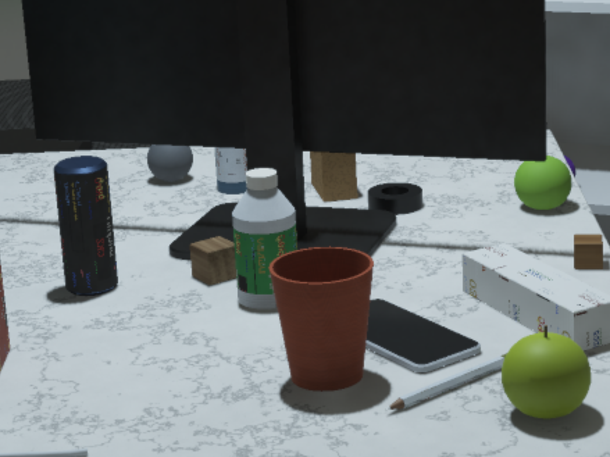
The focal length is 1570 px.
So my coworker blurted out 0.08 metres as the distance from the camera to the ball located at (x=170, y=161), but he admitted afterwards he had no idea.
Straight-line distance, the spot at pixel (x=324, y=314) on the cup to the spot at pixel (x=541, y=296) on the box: 0.22 metres.
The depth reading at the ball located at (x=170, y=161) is 1.91 metres.
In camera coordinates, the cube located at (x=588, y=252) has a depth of 1.58 metres.
